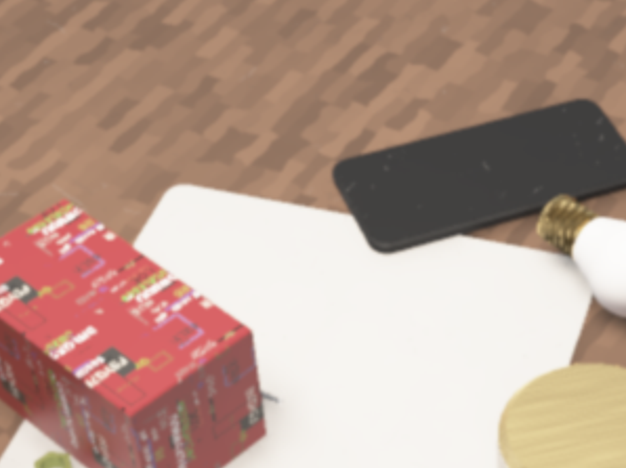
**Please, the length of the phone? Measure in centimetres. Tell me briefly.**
The longest visible dimension of the phone is 15.5 cm.

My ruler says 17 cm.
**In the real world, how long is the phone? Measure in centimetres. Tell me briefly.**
The overall length of the phone works out to 17 cm.

